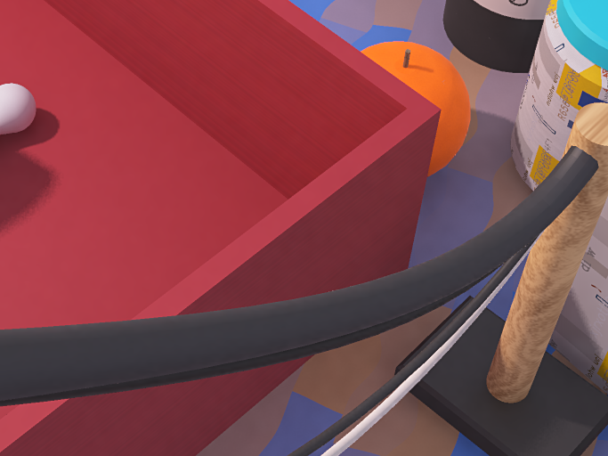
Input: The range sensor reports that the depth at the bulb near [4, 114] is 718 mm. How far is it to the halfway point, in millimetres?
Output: 359 mm
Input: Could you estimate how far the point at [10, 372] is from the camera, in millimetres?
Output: About 224 mm
